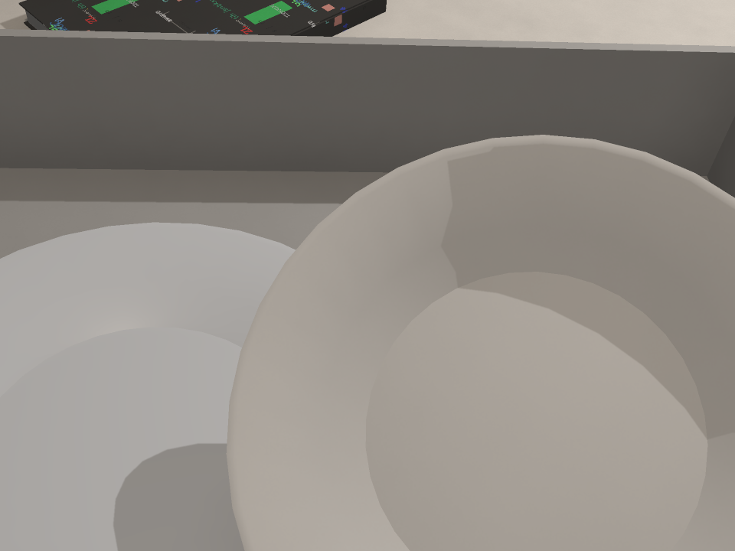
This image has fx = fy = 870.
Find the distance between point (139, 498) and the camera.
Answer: 29.7 cm.
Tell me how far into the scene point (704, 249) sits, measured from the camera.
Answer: 26.9 cm.
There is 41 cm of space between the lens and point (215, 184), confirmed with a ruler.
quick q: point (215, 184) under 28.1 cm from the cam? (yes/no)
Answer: No.
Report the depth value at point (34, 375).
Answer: 32.7 cm.
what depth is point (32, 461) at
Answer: 30.3 cm.
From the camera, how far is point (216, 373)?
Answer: 33.3 cm.
